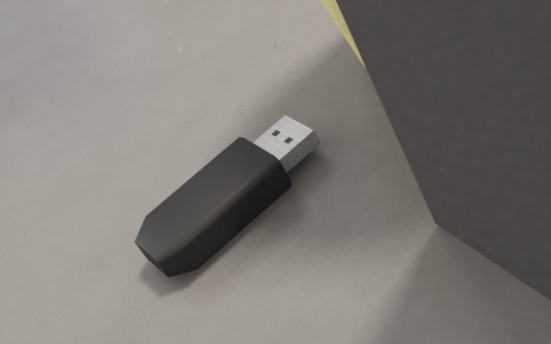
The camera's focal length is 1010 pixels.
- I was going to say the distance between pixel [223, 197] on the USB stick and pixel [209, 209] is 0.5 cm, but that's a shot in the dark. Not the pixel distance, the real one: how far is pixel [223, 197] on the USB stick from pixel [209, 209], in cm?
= 0.4
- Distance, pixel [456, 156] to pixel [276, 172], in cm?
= 6.4
